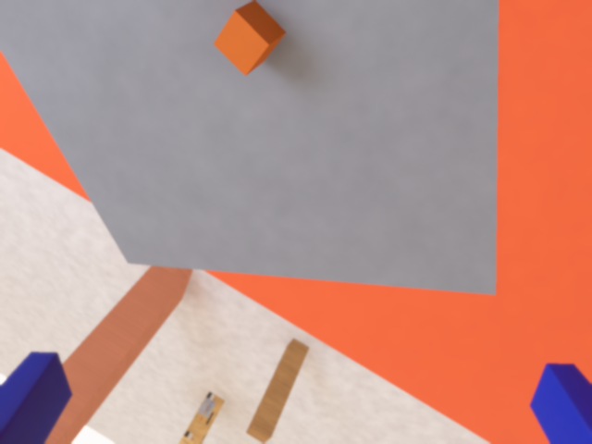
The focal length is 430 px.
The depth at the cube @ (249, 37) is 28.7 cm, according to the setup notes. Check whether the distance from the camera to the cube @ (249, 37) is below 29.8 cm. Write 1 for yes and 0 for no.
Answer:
1
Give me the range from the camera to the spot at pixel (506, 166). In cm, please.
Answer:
30.7
